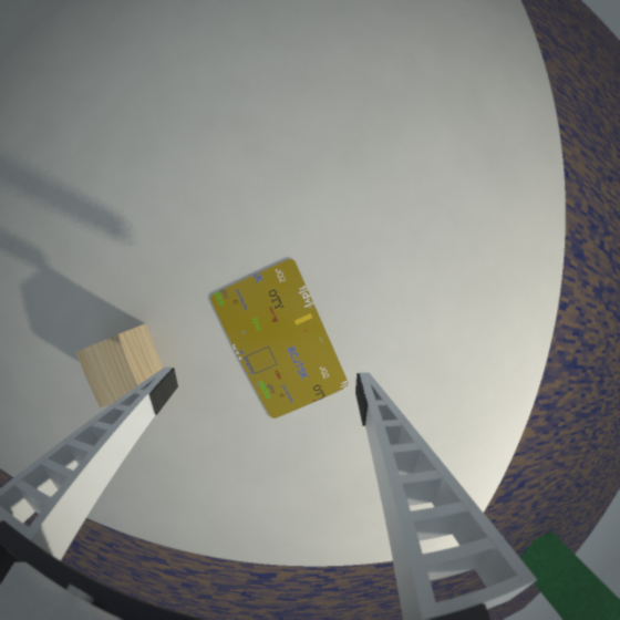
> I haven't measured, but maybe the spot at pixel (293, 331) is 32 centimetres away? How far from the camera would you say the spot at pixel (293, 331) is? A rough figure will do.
~17 centimetres
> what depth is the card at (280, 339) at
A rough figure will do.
~17 centimetres
